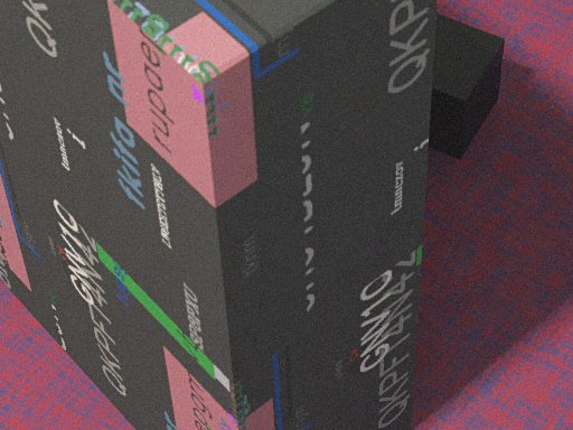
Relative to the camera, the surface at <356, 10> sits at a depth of 31.6 centimetres.
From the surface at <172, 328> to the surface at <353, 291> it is 4.4 centimetres.
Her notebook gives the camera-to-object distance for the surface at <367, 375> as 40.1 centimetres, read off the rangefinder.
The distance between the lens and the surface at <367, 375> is 40.1 centimetres.
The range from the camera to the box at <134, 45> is 29.1 centimetres.
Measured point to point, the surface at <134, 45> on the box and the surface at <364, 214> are 7.6 centimetres apart.
